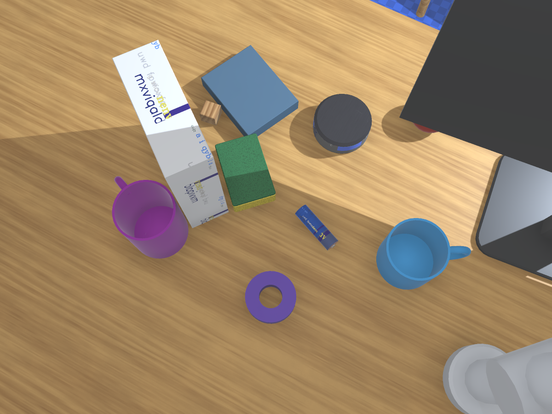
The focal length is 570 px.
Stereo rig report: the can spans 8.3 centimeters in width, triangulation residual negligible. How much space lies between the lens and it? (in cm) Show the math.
Actual size = 8.3 cm, as given
Endpoints: (314, 116), (369, 130)
Size in pixels = √((369 - 314)² + (130 - 116)²) = 57 px
Depth = focal length · actual size / size in pixels = 570 · 8.3 / 57 = 83.0 cm
